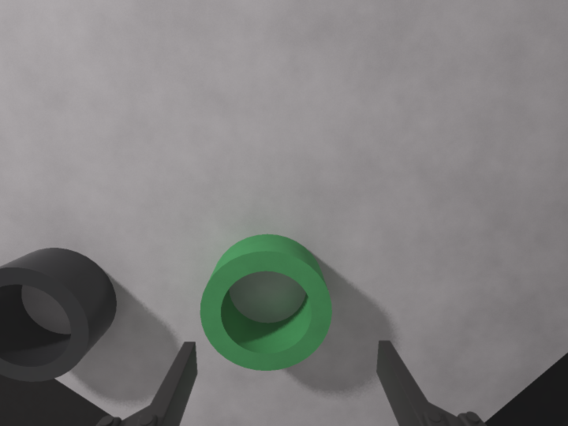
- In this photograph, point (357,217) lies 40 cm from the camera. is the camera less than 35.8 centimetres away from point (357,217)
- no
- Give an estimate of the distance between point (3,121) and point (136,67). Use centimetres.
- I get 16.7 centimetres.
